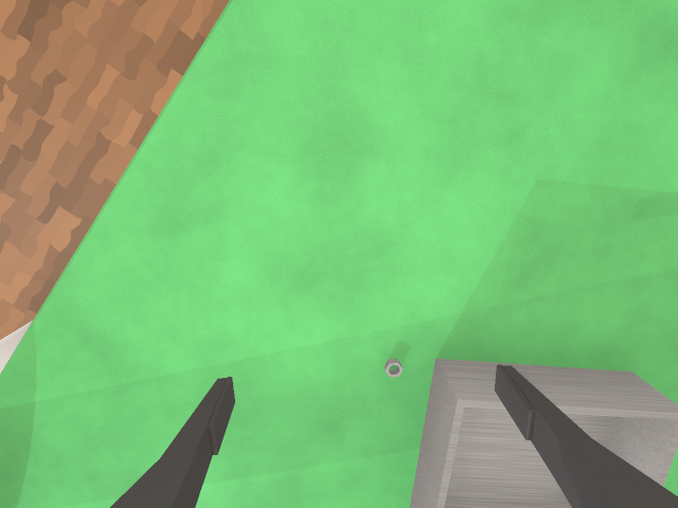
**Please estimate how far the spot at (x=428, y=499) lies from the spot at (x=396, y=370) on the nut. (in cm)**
~7.8 centimeters.

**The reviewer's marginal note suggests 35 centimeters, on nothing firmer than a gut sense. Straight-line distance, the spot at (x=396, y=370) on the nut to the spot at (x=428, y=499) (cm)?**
~7.8 centimeters.

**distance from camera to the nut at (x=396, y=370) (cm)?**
~25.8 centimeters.

